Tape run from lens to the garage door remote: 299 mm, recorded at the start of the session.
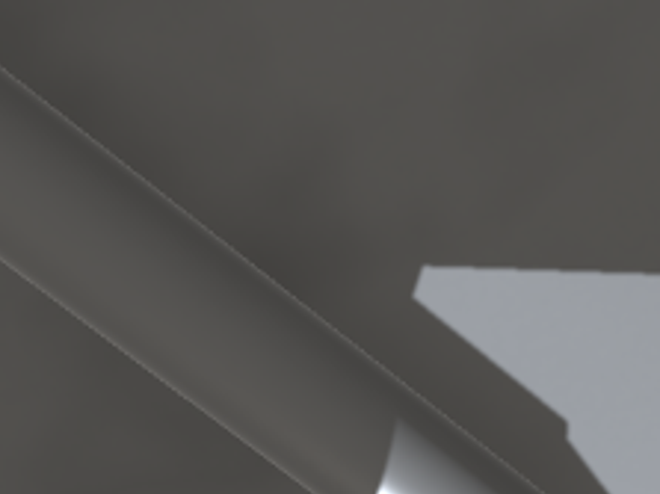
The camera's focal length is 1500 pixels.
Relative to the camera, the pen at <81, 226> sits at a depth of 96 mm.
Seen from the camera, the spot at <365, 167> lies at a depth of 104 mm.
